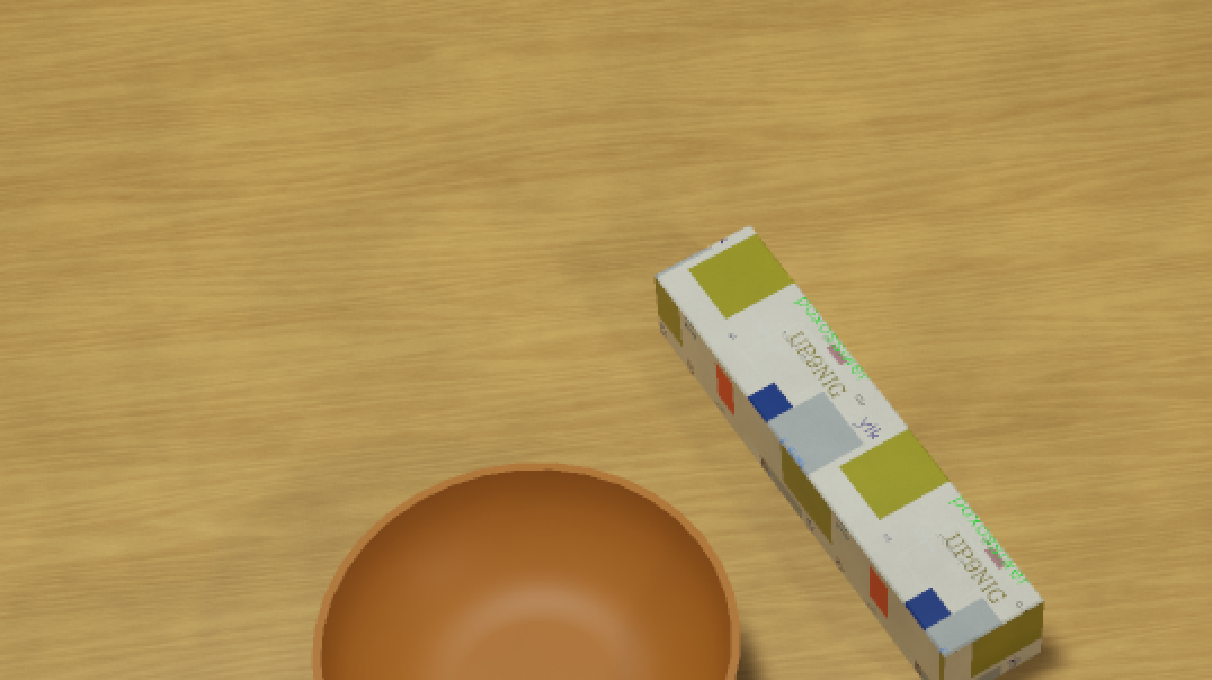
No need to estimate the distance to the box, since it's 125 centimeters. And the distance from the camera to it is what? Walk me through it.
Distance ≈ 125.0 cm (your figure)
So the depth is 125.0 cm.
